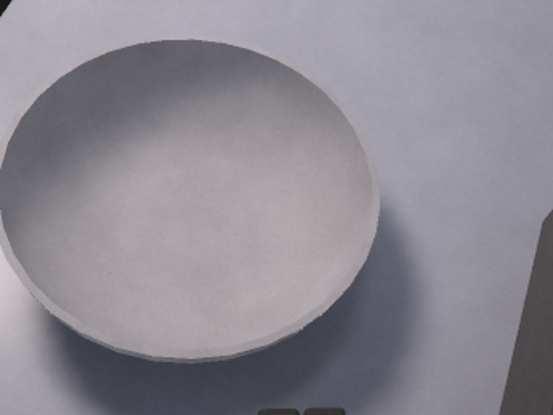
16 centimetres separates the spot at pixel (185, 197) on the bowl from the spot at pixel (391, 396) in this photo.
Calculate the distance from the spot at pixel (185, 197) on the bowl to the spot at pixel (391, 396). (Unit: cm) 16 centimetres
